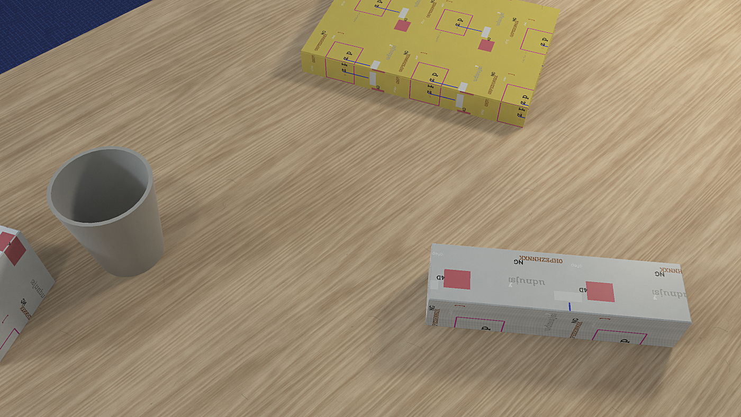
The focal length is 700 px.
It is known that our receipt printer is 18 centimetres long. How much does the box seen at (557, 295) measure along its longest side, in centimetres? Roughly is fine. About 18 centimetres.
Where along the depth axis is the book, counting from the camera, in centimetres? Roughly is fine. About 66 centimetres.
